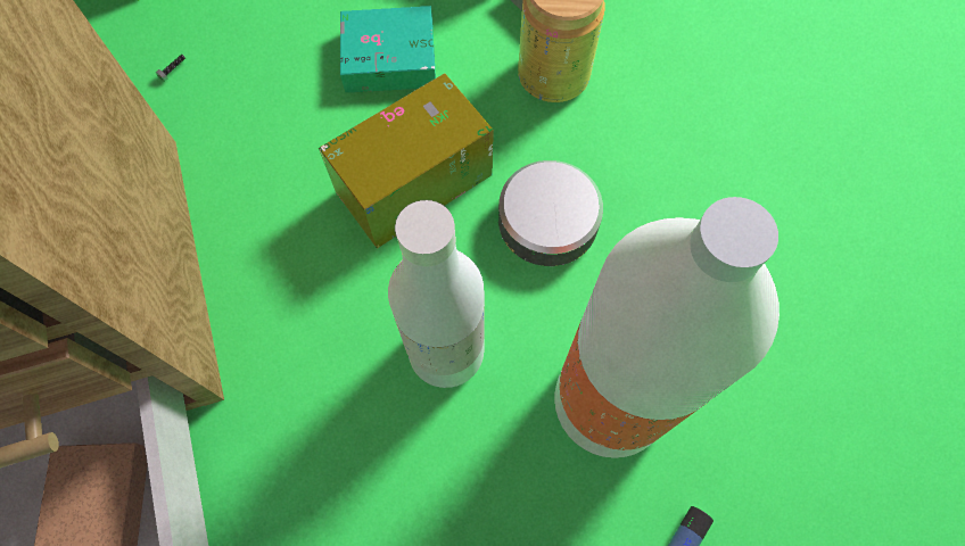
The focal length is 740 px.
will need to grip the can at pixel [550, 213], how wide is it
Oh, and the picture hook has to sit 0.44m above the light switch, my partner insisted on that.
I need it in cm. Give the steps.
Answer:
Distance ≈ 59.7 cm
Edge pixels: (499, 213), (602, 213)
Apparent size = 602 − 499 = 103 px
Physical size = distance × apparent size ÷ focal length = 59.7 × 103 ÷ 740 = 8.3 cm
